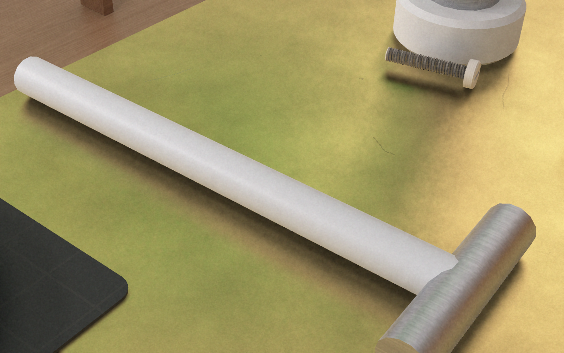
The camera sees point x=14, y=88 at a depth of 224.9 centimeters.
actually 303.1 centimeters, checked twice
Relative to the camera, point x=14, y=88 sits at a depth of 303.1 centimeters.
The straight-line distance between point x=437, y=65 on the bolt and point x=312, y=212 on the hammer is 25 centimeters.
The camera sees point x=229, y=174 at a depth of 57.9 centimeters.
